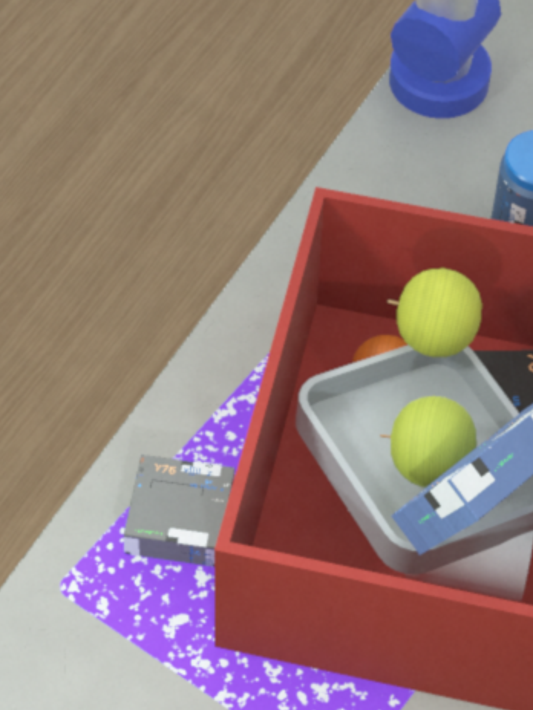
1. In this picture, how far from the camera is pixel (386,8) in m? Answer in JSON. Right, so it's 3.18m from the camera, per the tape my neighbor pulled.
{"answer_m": 3.18}
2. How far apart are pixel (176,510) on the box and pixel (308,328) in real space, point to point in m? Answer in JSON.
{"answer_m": 0.25}
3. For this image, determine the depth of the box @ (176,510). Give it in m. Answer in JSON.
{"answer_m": 1.9}
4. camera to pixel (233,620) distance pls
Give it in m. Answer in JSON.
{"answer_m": 1.81}
